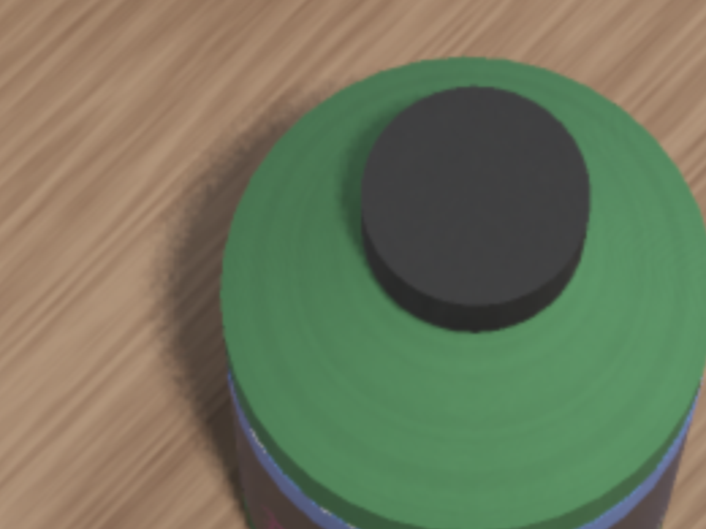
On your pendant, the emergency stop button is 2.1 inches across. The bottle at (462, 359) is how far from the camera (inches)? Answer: 23.3
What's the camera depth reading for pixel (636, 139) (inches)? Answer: 24.4
